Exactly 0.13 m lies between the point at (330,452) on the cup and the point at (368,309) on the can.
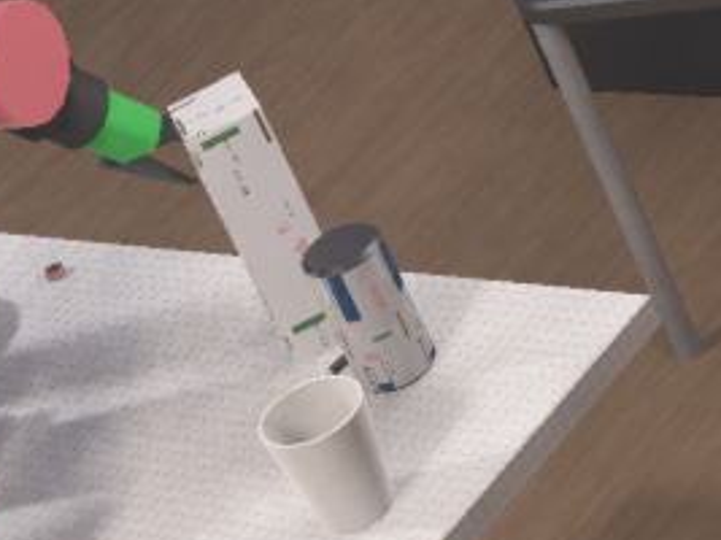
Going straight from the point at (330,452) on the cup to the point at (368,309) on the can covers 0.13 m.
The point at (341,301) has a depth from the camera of 2.29 m.
